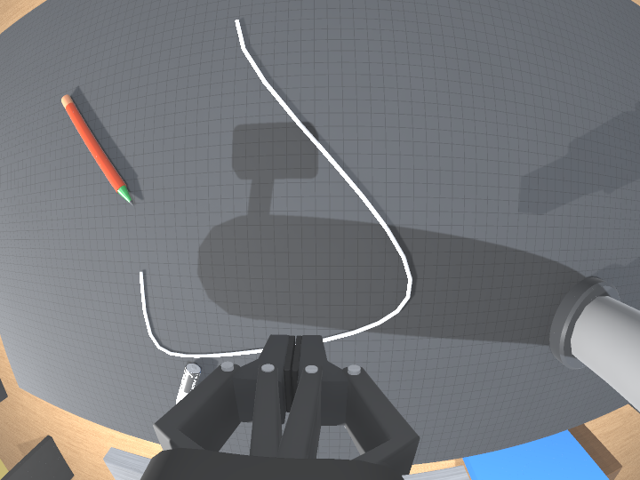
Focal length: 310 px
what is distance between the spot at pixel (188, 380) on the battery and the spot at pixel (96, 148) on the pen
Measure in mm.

Approximately 215mm

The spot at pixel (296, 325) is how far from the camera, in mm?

Approximately 231mm

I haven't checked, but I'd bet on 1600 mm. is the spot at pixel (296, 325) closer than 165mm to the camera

No

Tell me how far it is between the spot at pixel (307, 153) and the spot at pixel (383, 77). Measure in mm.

Approximately 80mm

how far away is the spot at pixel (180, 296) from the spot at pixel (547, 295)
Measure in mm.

Approximately 314mm

